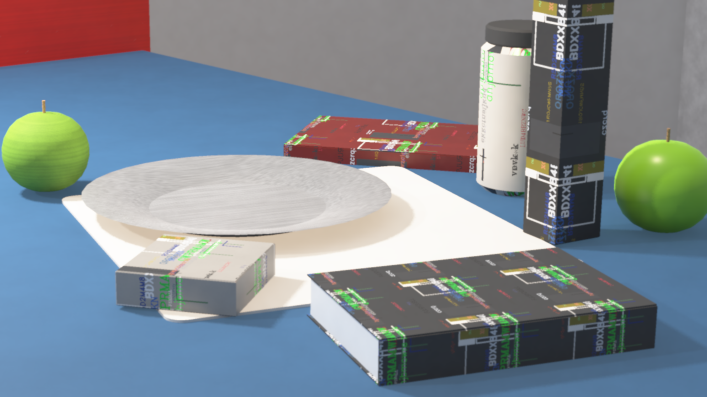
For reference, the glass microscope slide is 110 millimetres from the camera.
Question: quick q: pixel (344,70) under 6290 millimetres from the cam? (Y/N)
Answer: Y

